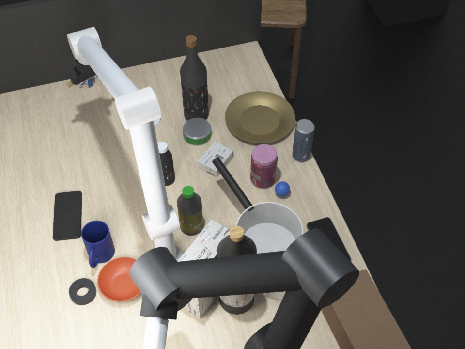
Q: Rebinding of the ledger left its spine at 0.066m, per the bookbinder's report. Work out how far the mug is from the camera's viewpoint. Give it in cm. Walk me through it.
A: True size ~ 6.6 cm
Edges: (85, 246), (111, 239)
Size in pixels = sqrt((111 - 85)**2 + (246 - 239)**2) = 27 px
Focal length ~ 630 px
Depth = focal length * true size / size in pixels = 630 * 6.6 / 27 = 154.0 cm
